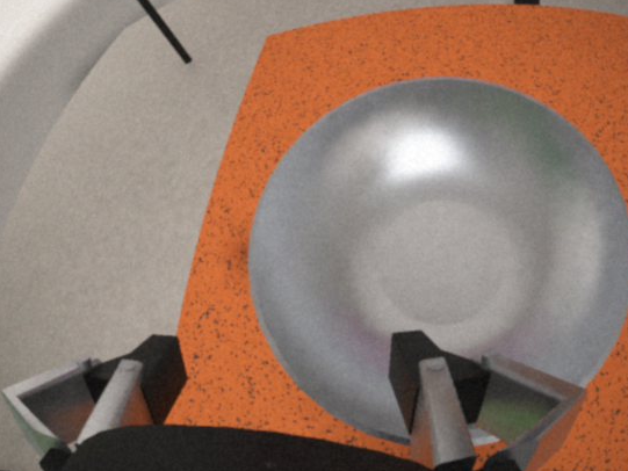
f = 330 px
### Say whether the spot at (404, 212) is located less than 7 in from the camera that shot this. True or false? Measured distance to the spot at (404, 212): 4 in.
true

